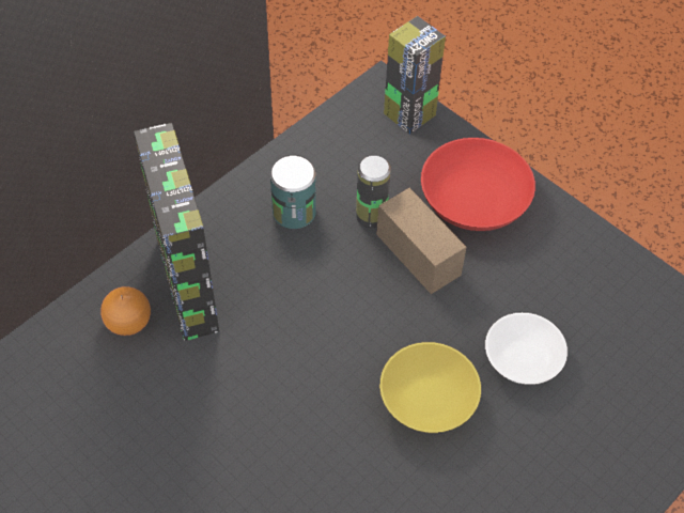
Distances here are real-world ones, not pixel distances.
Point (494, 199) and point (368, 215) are 0.23 m apart.
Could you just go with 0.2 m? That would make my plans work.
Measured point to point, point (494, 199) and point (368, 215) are 0.23 m apart.
